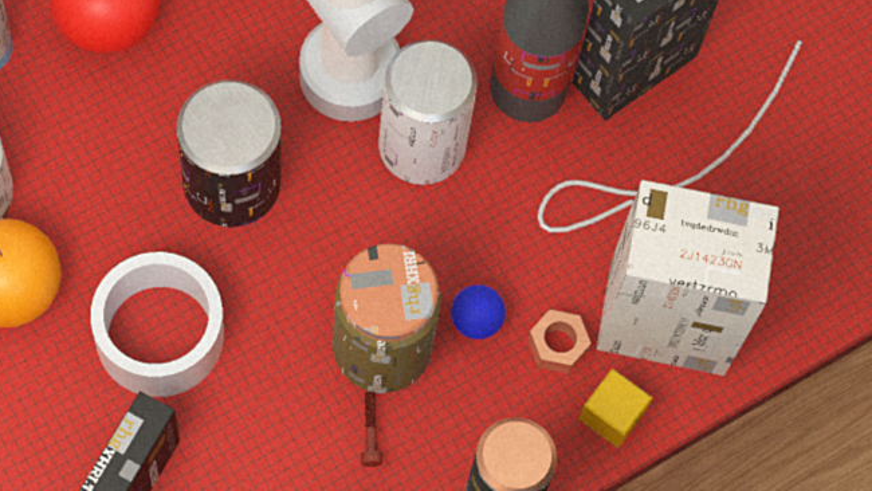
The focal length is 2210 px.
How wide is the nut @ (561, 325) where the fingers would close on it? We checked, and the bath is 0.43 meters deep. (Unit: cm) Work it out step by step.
Distance from the camera ≈ 160.2 cm
Endpoints: (528, 335), (587, 347)
Span in pixels = √((587 − 528)² + (347 − 335)²) = 60 px
Actual span = distance from the camera × span in pixels ÷ focal length = 160.2 × 60 ÷ 2210 = 4.3 cm
